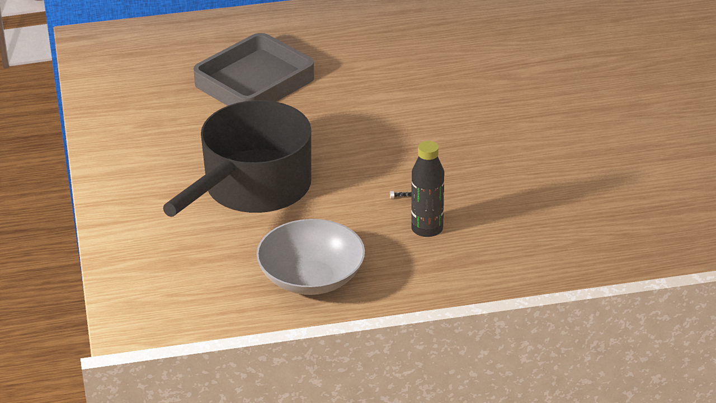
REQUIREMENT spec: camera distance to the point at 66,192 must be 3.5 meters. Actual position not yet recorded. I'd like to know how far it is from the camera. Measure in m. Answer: 4.3 meters
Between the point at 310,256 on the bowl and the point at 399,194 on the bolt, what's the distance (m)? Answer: 0.2 meters
